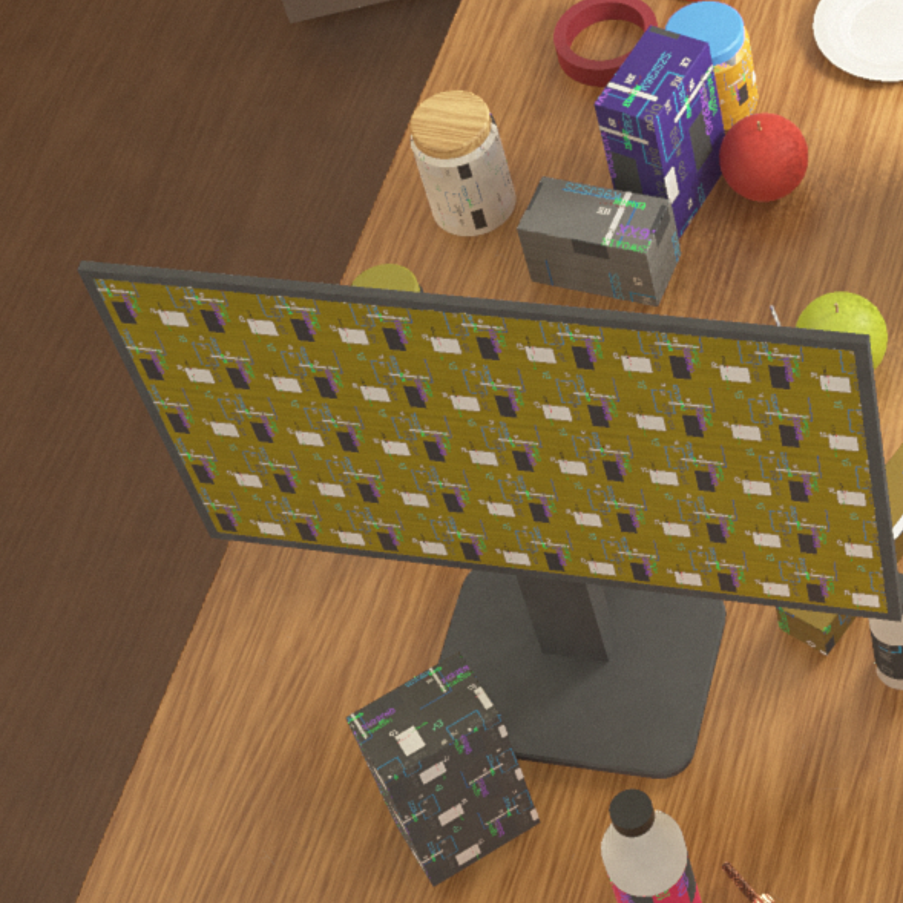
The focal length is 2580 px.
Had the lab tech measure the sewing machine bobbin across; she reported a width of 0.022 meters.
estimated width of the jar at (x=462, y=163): 0.08 meters
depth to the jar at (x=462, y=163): 2.26 meters
